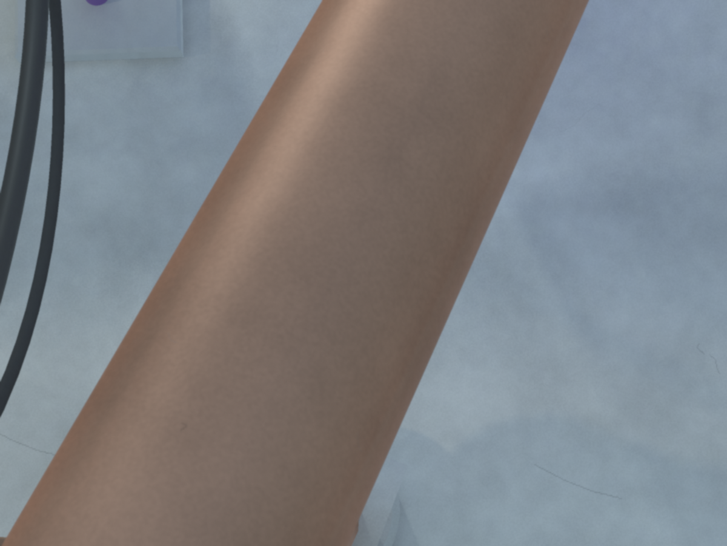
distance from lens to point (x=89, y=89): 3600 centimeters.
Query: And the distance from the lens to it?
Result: 3600 centimeters can't be right. It looks like about 89.7 centimeters.
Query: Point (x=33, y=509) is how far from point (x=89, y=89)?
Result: 67 centimeters
